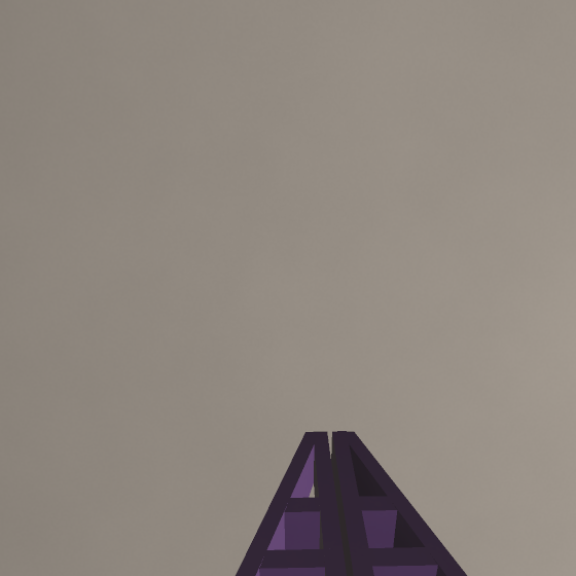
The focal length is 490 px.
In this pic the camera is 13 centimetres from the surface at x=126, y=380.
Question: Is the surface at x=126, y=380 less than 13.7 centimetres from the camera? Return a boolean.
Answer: true

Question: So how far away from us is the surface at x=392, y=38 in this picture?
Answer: 12.2 centimetres.

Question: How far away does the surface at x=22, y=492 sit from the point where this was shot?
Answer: 13.3 centimetres.

